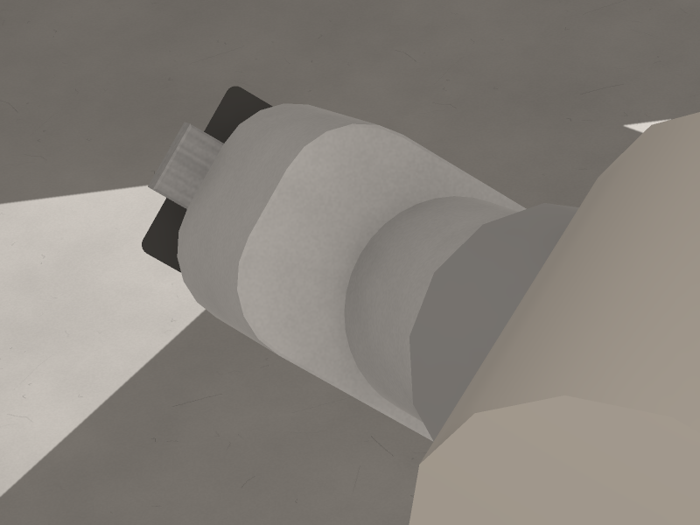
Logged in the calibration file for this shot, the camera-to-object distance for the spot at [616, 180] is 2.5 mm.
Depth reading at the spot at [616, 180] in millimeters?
2.5 mm can't be right. It looks like about 461 mm.
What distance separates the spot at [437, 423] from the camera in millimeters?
It's roughly 501 mm from the lens.
